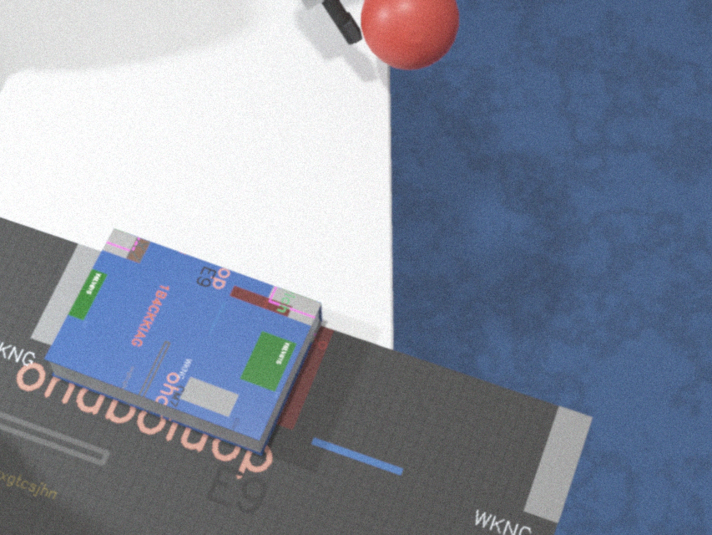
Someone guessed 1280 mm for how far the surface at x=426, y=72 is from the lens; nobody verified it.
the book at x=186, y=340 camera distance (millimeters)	1185
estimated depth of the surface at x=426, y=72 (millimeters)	2270
